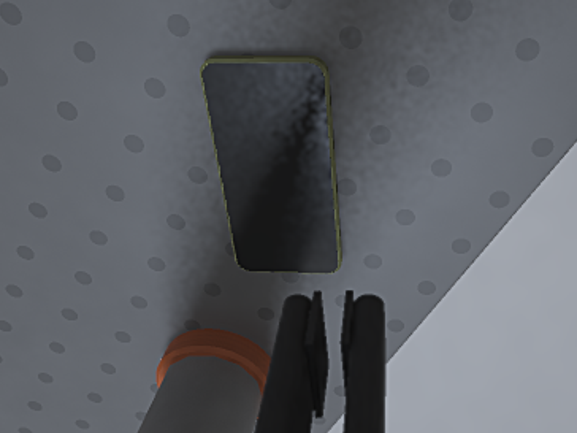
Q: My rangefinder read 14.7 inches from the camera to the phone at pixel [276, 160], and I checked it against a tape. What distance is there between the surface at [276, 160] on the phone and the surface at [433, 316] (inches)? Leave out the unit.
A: 52.4
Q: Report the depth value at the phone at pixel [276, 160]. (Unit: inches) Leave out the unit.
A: 14.7
